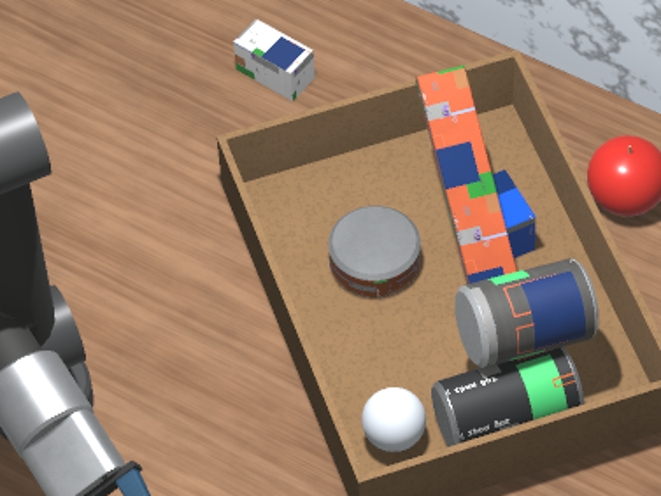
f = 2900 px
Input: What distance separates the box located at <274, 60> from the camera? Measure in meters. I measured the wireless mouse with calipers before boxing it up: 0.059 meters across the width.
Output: 2.79
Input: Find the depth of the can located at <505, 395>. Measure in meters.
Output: 2.53
